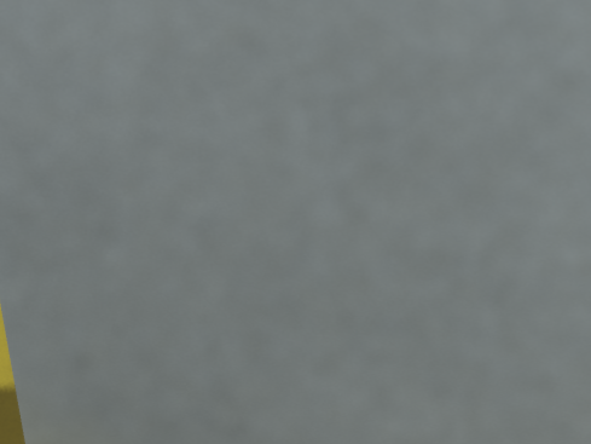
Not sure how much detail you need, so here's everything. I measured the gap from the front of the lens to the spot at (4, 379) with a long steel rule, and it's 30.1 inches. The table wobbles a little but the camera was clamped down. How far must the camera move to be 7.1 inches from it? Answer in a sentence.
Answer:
That would be 23 inches.
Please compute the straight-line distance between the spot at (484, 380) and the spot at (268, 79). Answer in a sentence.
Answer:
I get 4.8 inches.
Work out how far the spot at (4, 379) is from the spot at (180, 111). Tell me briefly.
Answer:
Straight line: 11.9 inches.
